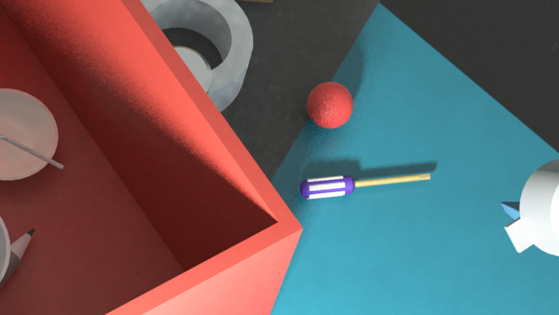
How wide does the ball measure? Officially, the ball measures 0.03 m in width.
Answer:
0.03 m
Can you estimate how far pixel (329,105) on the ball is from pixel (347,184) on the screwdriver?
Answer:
roughly 0.05 m
